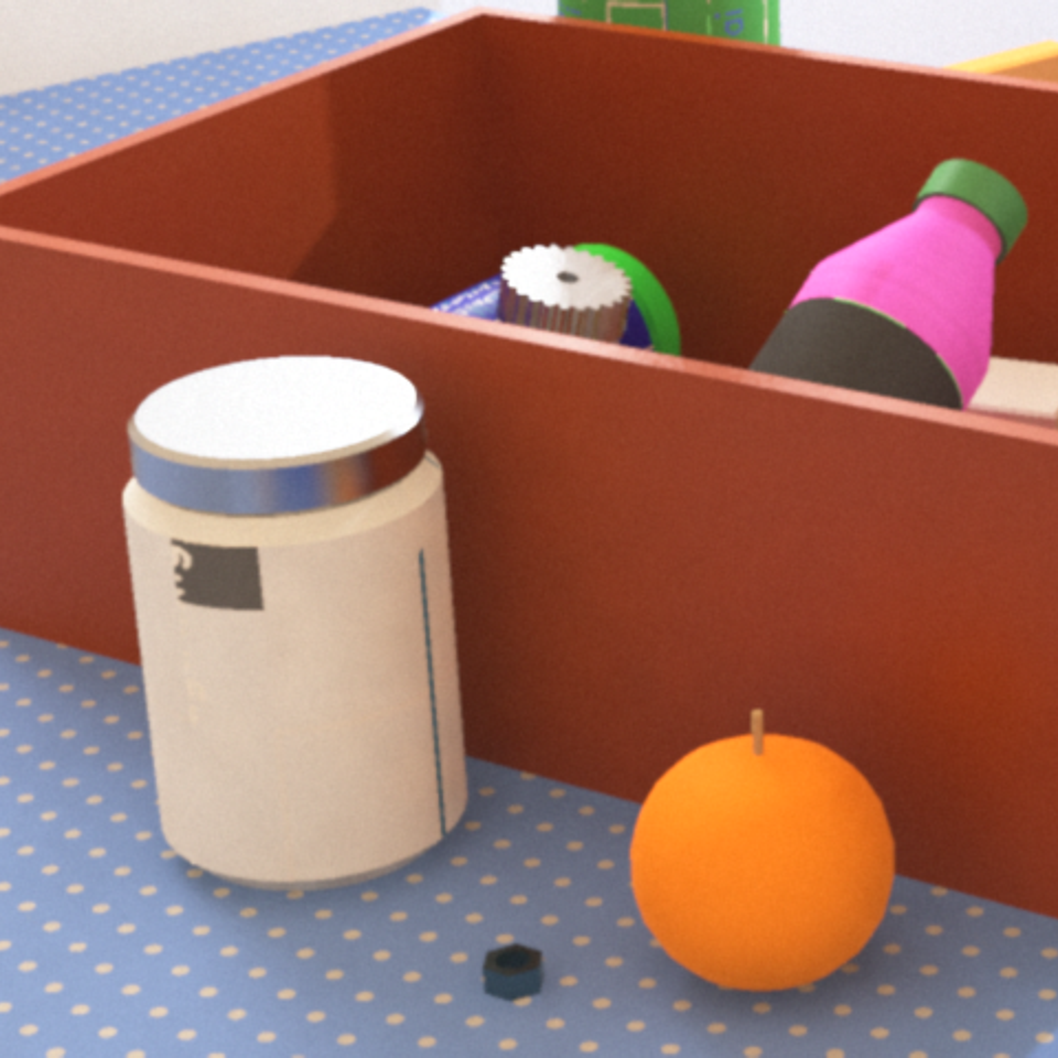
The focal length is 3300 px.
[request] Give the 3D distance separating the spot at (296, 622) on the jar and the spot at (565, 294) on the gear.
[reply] About 0.239 m, straight-line.
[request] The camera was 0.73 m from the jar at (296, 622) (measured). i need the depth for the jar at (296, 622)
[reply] That's 0.73 m.
